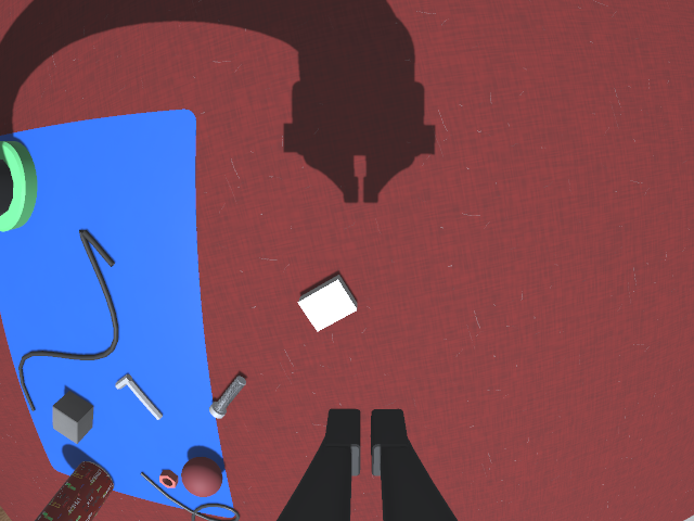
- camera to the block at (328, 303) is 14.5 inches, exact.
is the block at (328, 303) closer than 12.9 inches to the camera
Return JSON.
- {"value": false}
